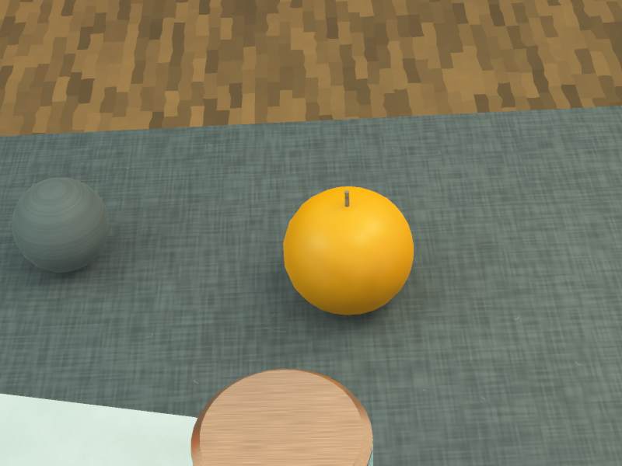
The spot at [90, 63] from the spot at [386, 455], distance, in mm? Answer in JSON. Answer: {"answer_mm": 2009}
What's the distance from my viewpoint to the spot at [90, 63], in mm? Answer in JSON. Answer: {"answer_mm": 2460}
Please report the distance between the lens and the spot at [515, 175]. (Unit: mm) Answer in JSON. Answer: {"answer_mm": 738}
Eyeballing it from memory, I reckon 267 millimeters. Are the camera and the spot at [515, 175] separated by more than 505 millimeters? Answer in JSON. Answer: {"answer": true}
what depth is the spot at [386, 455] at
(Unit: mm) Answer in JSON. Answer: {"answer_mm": 580}
